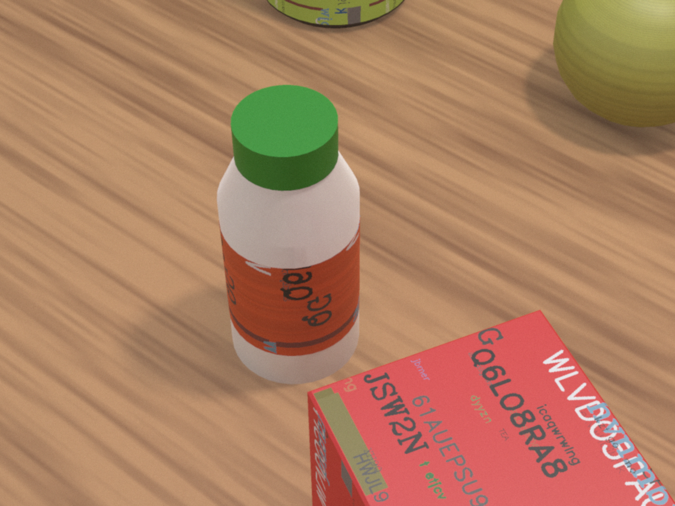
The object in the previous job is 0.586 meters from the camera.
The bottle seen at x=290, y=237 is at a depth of 0.359 meters.
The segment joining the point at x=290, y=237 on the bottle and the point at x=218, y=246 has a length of 0.095 meters.
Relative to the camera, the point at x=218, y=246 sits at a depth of 0.45 meters.
